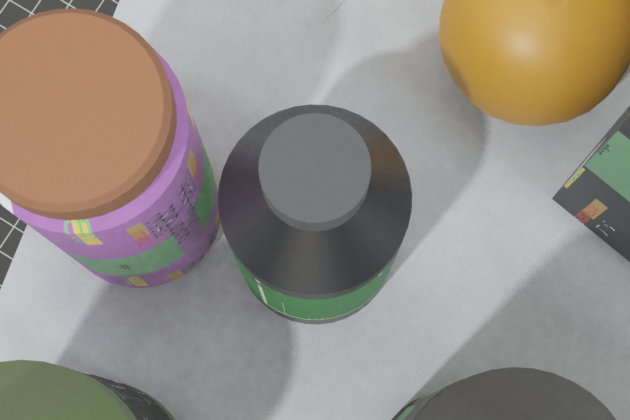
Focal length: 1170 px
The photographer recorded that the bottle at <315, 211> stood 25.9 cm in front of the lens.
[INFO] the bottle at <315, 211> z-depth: 25.9 cm
